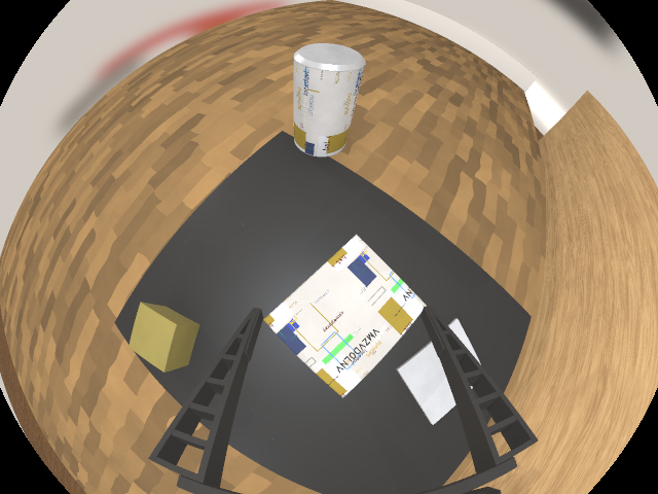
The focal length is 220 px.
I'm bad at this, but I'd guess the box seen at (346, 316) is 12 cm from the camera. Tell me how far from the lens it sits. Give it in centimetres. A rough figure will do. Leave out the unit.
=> 15
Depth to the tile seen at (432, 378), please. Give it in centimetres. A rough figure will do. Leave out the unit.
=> 18
